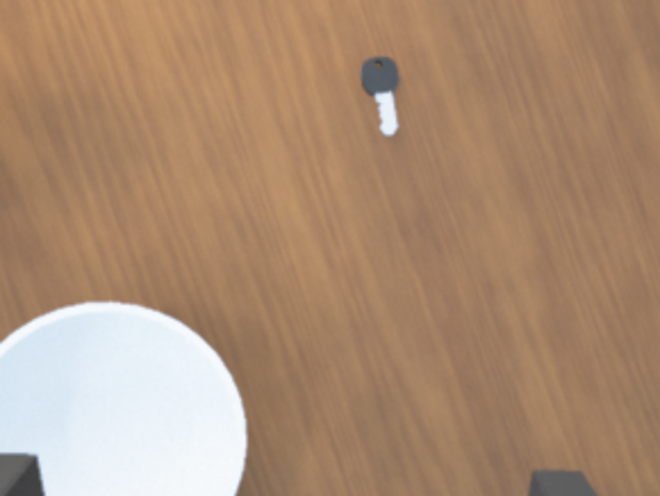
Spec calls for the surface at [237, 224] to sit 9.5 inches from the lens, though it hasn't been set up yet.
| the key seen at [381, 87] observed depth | 10.8 inches |
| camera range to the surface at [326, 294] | 10.6 inches |
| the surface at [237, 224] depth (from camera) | 10.5 inches |
